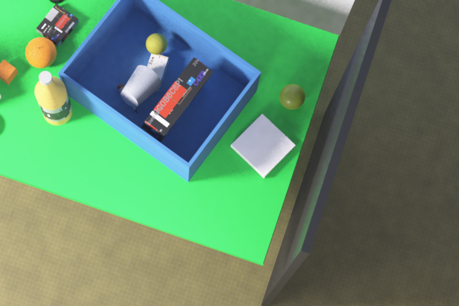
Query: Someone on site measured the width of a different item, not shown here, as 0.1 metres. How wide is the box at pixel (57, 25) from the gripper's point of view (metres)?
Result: 0.08 metres
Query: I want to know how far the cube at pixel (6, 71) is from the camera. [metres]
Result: 2.98 metres
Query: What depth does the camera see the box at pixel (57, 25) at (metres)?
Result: 3.03 metres
